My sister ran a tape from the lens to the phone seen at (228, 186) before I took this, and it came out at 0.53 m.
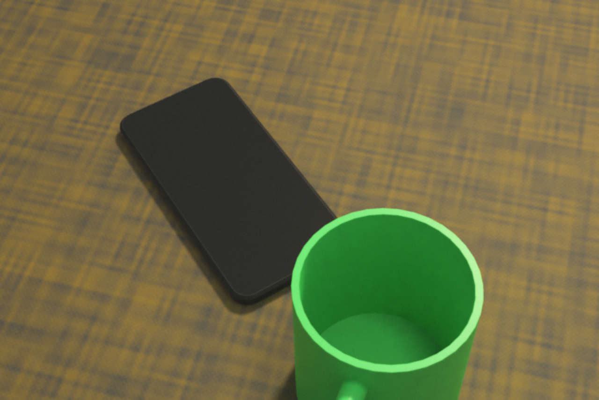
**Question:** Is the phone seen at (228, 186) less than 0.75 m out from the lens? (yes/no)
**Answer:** yes

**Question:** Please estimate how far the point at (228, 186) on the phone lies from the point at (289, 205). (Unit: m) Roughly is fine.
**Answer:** 0.04

